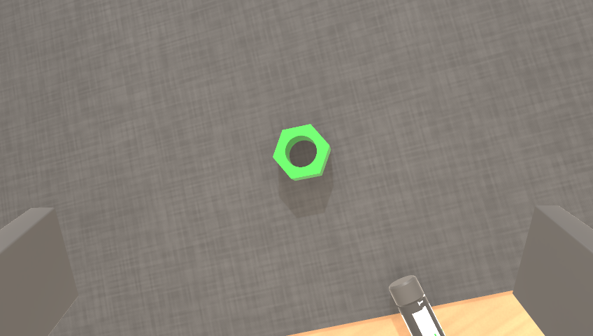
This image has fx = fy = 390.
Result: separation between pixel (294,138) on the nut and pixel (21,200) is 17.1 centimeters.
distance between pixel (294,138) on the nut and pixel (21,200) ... 17.1 centimeters.
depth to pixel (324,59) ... 21.4 centimeters.
